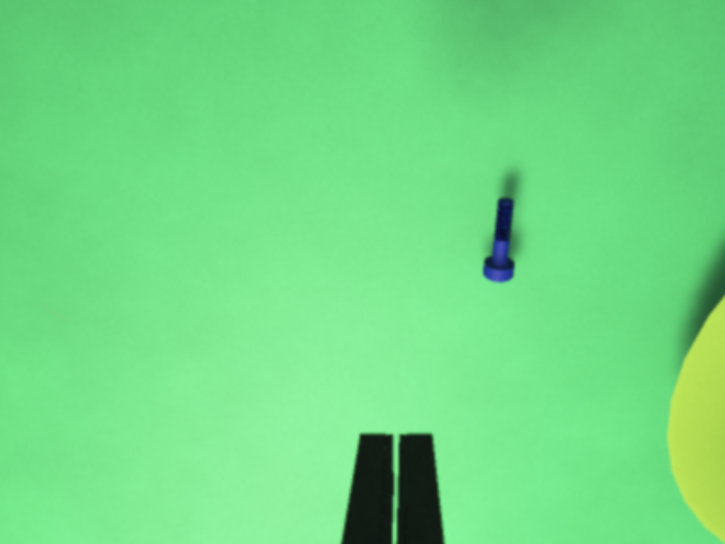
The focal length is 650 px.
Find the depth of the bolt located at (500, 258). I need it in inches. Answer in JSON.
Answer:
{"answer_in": 7.5}
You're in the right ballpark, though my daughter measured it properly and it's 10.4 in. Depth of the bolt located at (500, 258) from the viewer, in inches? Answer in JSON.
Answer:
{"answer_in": 10.4}
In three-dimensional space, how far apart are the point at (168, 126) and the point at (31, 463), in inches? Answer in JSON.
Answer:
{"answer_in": 8.4}
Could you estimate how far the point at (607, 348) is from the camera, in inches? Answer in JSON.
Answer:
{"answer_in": 11.6}
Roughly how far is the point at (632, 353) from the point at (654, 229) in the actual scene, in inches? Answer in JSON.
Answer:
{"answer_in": 2.5}
